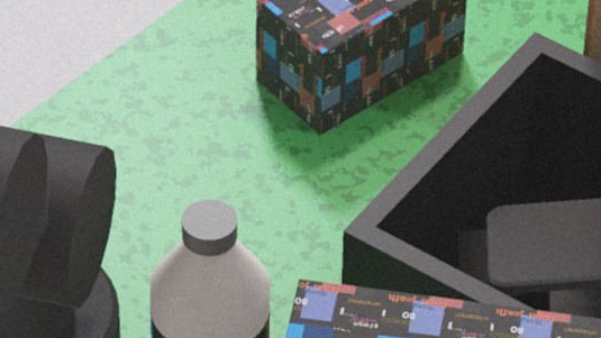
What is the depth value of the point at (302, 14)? 6.7 ft
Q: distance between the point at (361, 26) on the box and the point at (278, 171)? 0.3 ft
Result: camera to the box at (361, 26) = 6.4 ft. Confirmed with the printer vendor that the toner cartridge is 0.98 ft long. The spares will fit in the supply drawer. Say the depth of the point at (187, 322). 5.6 ft
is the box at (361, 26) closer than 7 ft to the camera yes
